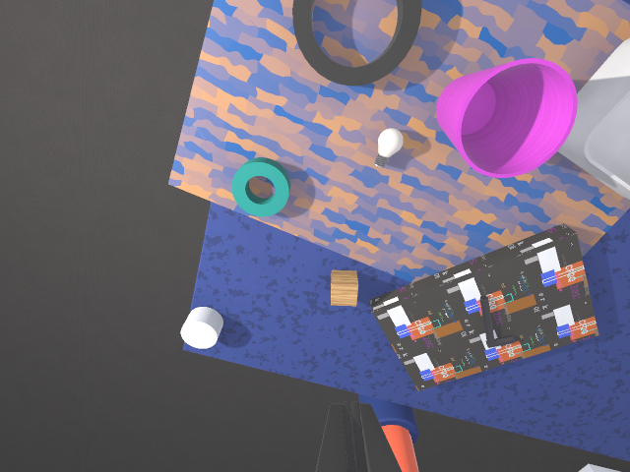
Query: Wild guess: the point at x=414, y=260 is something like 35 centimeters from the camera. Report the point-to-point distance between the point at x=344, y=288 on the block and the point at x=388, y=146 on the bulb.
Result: Measured point to point, the point at x=344, y=288 on the block and the point at x=388, y=146 on the bulb are 16.9 centimeters apart.
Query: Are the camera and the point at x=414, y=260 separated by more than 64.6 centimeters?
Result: no
